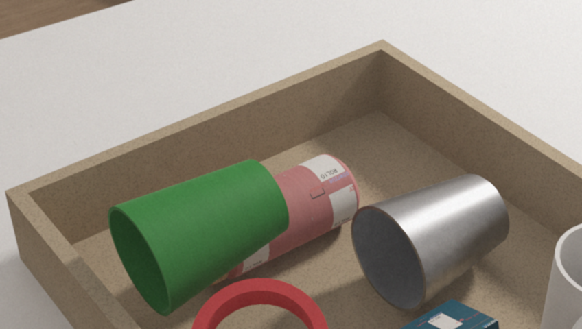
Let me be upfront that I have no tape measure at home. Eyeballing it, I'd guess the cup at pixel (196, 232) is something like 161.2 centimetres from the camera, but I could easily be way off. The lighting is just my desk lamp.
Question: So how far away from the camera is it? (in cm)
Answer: I'd say 73.4 centimetres.

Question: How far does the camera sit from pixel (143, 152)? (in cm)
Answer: Maybe 89.4 centimetres.

